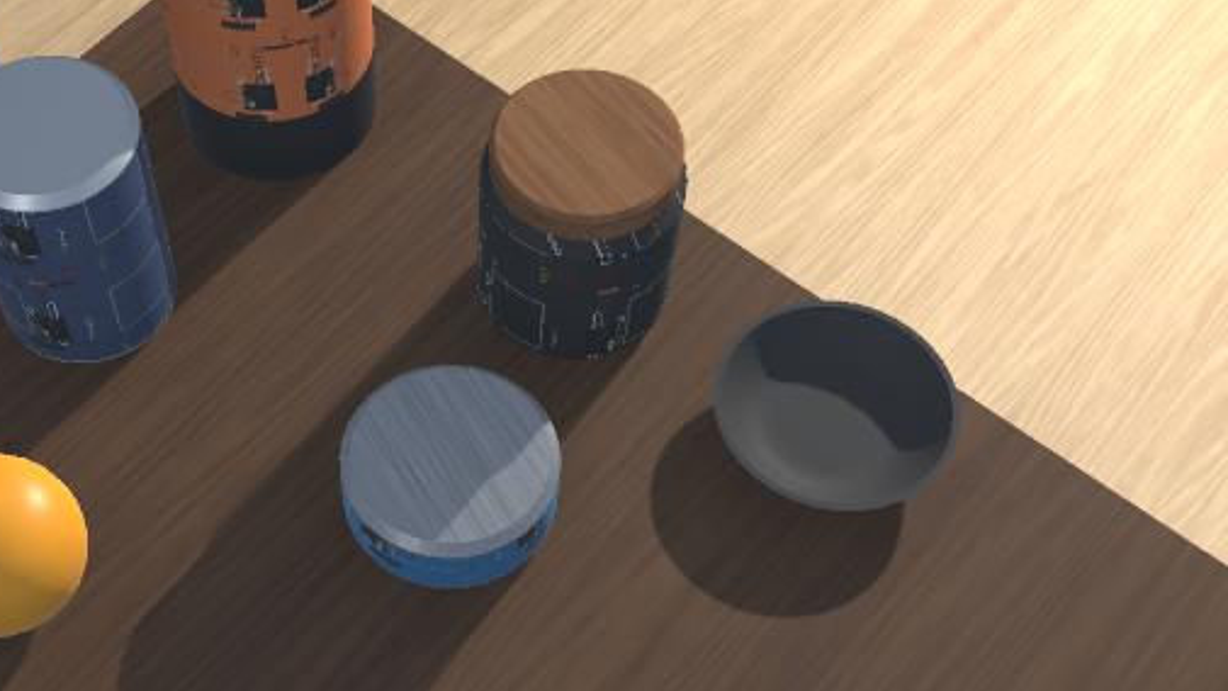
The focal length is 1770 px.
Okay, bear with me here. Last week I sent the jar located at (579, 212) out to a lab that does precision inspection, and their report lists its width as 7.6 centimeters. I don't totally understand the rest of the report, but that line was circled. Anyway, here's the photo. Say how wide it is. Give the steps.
True span ≈ 7.6 cm (from the question)
So the width is 7.6 cm.
